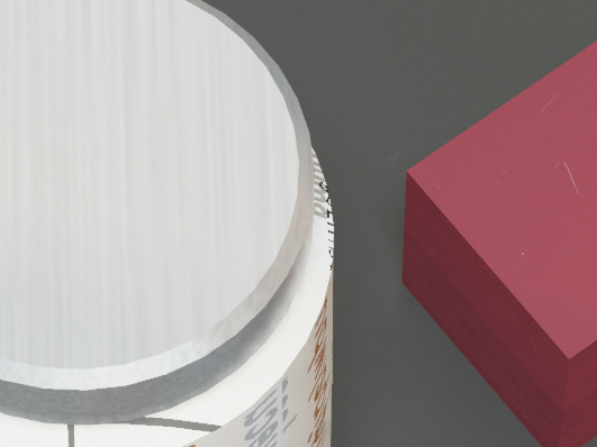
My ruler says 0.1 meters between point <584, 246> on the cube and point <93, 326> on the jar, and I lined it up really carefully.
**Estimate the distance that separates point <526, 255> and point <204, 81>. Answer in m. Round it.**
Straight line: 0.08 meters.

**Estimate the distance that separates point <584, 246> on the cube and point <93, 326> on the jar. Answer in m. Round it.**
The answer is 0.1 meters.

